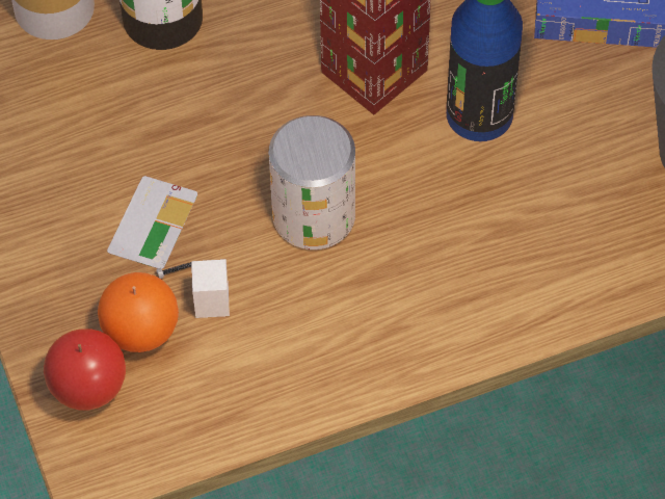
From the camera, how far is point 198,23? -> approximately 2.1 m
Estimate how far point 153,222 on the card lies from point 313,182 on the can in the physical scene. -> approximately 0.18 m
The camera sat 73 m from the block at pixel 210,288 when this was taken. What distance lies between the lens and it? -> Roughly 1.9 m. The 73 m figure must have the wrong number or unit.
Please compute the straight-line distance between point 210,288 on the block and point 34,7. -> approximately 0.35 m
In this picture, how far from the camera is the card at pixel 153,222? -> approximately 1.99 m
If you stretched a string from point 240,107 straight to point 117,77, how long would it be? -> approximately 0.12 m
